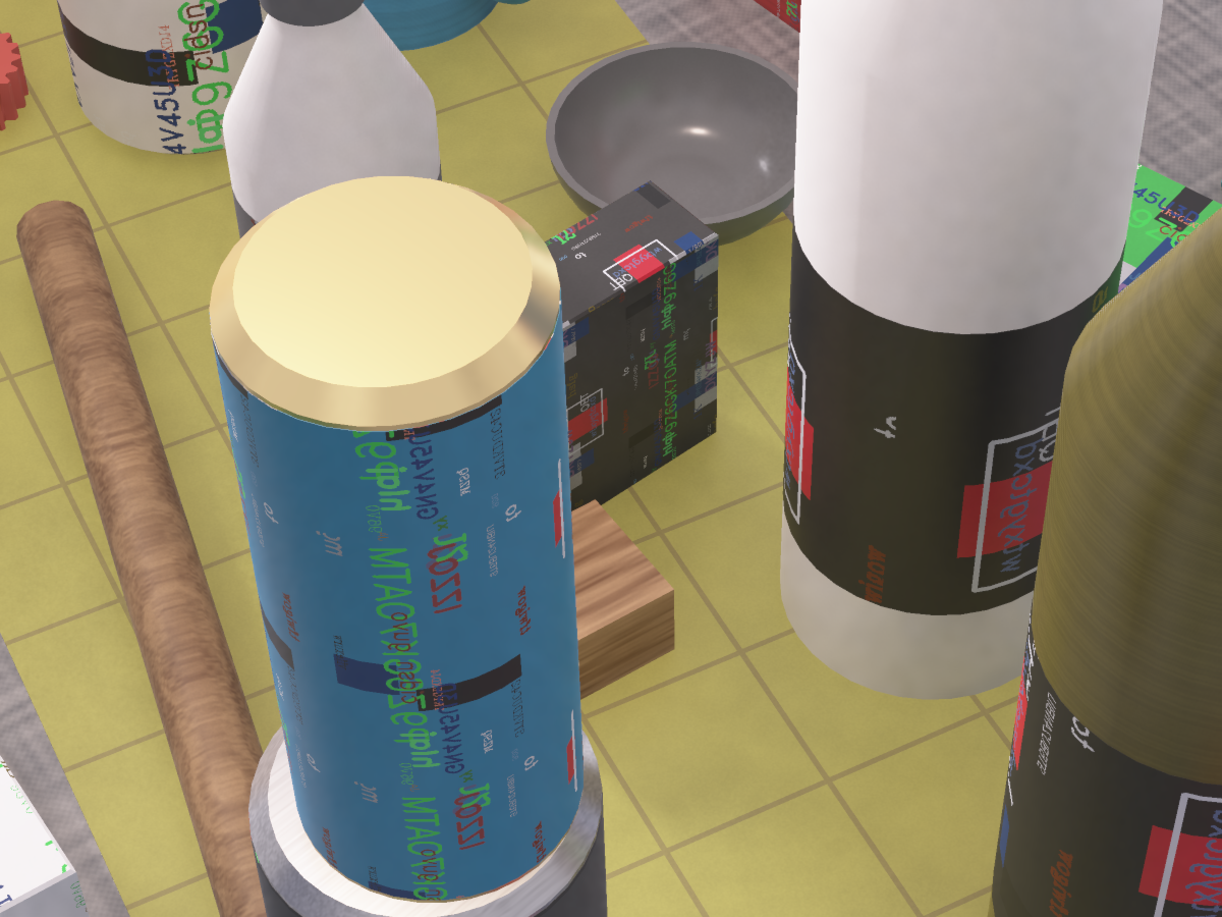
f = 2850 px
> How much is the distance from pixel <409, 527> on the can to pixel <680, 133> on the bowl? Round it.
59 cm
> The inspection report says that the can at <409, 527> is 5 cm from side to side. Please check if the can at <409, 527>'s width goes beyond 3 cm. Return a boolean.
true
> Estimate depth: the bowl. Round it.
97 cm
